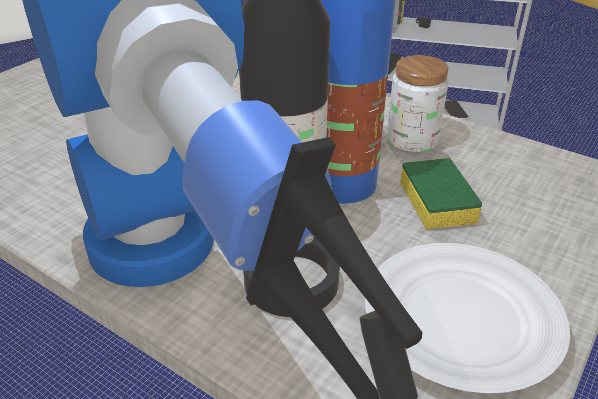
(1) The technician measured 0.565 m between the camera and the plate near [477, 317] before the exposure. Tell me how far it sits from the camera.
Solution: 0.565 m
